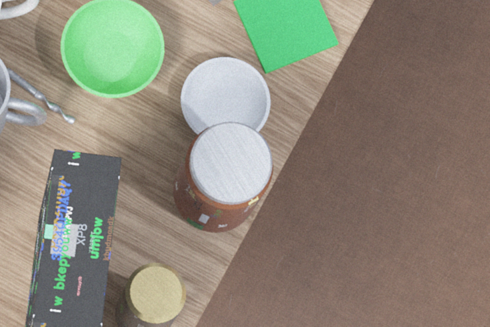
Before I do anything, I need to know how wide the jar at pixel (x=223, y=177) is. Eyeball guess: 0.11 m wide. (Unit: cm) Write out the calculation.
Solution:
Distance ≈ 224.3 cm
Opposite edges: (187, 153), (259, 201)
Size in pixels = √((259 − 187)² + (201 − 153)²) = 87 px
Focal length ≈ 2560 px
Physical size = distance × size in pixels ÷ focal length = 224.3 × 87 ÷ 2560 = 7.6 cm
